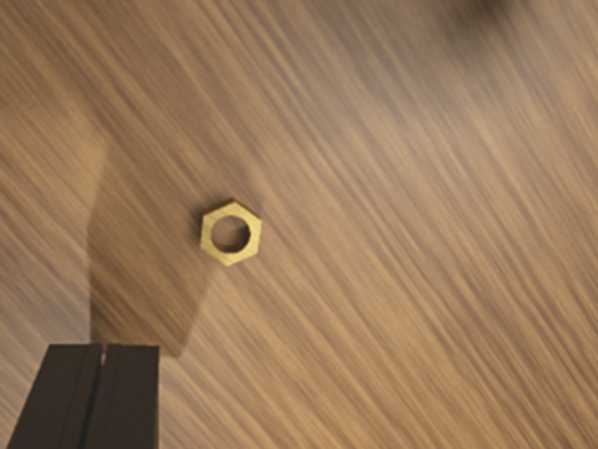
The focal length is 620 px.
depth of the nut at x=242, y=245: 0.107 meters
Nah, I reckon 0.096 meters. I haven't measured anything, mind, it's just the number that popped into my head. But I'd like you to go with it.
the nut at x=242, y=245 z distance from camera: 0.107 meters
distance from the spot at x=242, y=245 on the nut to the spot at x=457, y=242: 0.038 meters
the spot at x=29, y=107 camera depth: 0.098 meters
